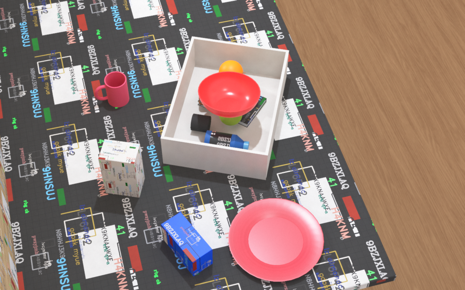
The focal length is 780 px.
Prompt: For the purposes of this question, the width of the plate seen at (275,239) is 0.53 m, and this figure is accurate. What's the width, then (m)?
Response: 0.53 m

